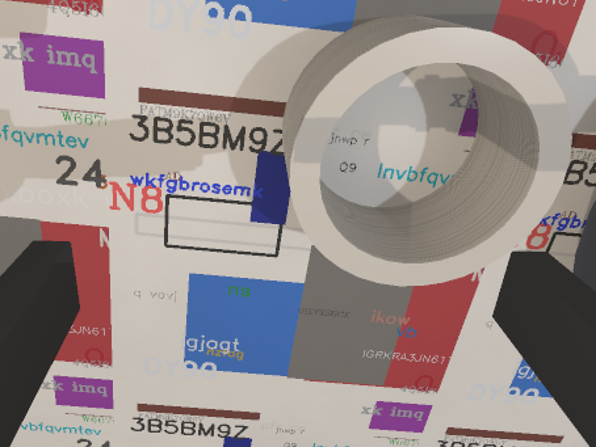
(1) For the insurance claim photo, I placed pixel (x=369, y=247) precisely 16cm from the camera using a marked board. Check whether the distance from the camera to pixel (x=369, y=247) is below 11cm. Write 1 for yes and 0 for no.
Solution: 0
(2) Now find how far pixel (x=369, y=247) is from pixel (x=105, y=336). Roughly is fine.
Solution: 13cm
